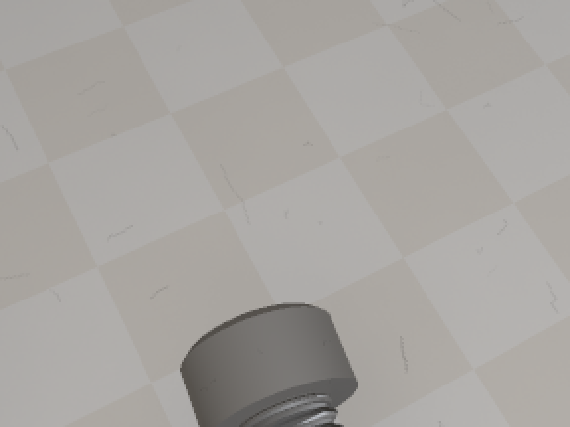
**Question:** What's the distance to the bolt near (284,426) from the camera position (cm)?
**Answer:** 13.3 centimetres

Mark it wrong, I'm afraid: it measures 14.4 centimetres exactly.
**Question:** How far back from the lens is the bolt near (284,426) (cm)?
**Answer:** 14.4 centimetres

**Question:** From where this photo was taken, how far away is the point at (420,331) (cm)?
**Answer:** 17.8 centimetres

